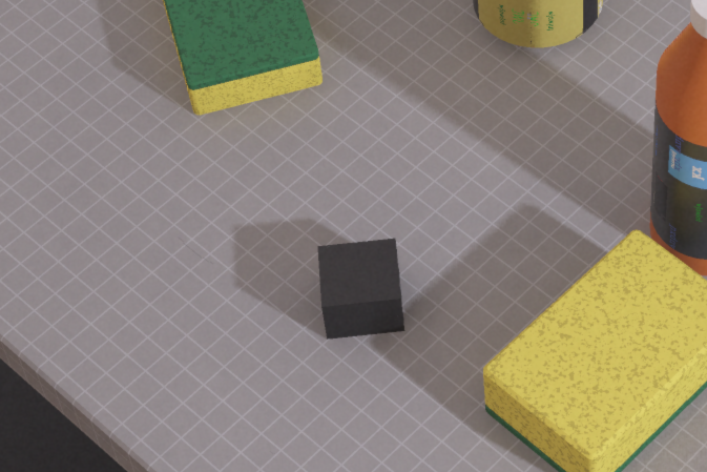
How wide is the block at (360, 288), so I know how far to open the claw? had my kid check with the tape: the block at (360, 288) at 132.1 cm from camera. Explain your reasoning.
Depth ≈ 132.1 cm (given)
Endpoints: (321, 292), (399, 284)
Size in the image = √((399 - 321)² + (292 - 284)²) = 78 px
Focal length ≈ 2220 px
Physical size = depth × size in the image / focal length = 132.1 × 78 / 2220 = 4.6 cm
